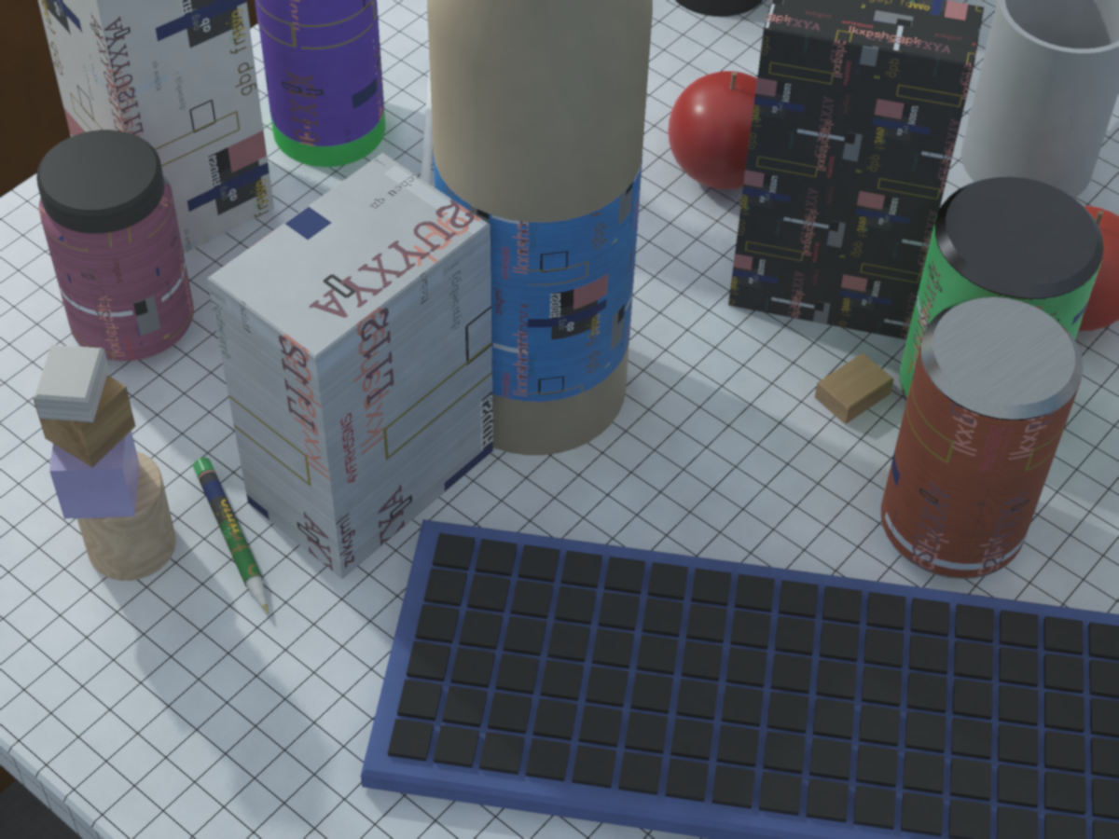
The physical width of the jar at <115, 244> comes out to 6 centimetres.
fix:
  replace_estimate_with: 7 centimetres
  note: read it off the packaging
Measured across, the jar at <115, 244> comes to 7 centimetres.
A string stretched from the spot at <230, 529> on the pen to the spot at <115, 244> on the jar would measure 17 centimetres.
